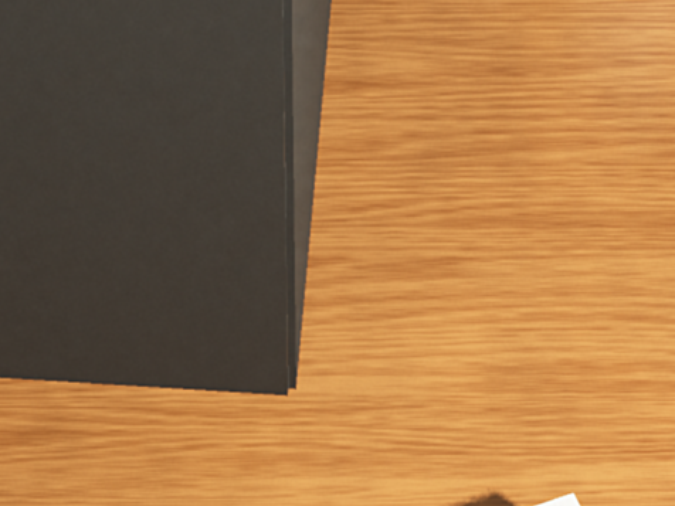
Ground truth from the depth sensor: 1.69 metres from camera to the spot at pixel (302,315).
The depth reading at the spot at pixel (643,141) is 1.74 metres.
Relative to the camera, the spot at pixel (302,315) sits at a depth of 1.69 metres.
